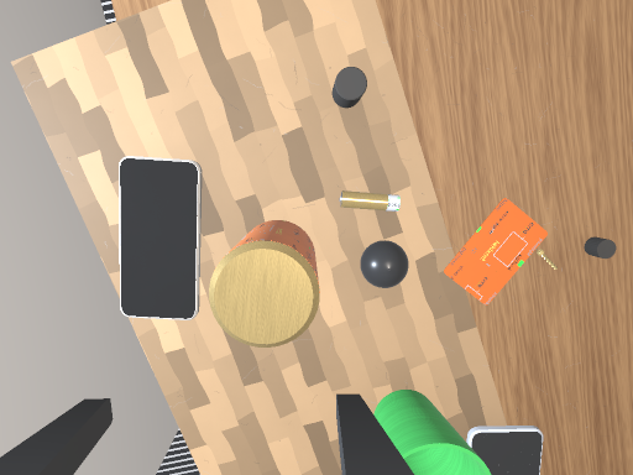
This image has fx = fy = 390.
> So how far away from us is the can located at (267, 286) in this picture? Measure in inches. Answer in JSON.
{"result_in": 8.9}
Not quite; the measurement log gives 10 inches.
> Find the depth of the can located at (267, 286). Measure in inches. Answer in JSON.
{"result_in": 10}
